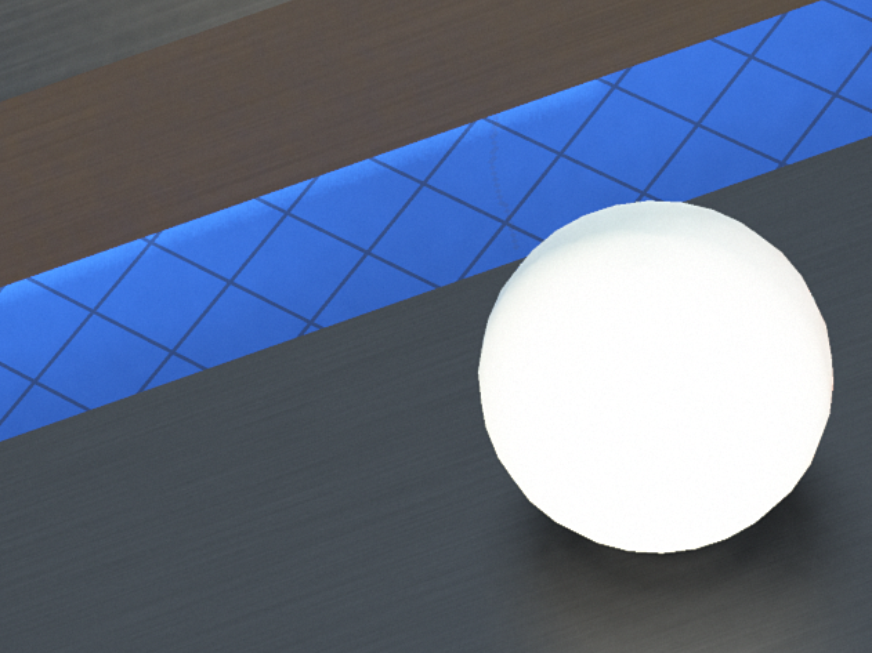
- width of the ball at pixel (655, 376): 42 millimetres
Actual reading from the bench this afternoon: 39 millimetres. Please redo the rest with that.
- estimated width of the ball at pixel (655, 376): 39 millimetres
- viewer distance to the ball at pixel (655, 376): 572 millimetres
